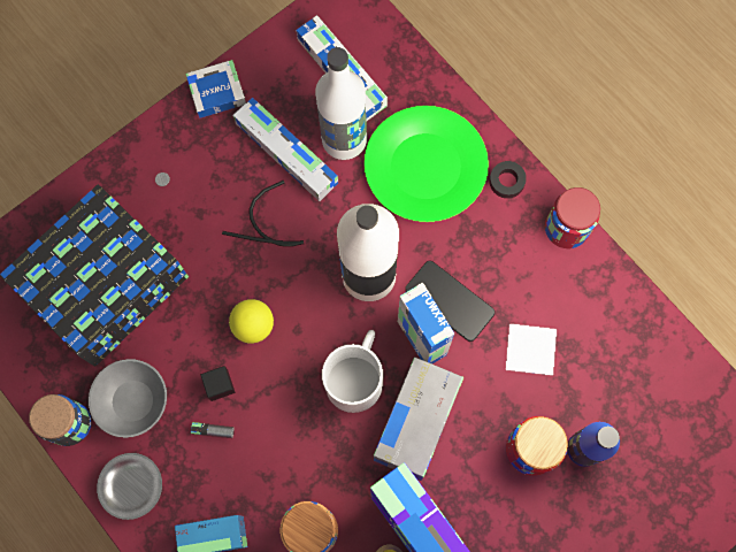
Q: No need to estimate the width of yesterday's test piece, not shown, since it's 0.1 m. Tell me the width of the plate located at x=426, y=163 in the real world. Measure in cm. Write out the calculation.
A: Depth ≈ 171.4 cm
Edge pixels: (365, 163), (487, 163)
Apparent size = 487 - 365 = 122 px
Focal length ≈ 1030 px
True size = depth · apparent size / focal length = 171.4 · 122 / 1030 = 20.3 cm
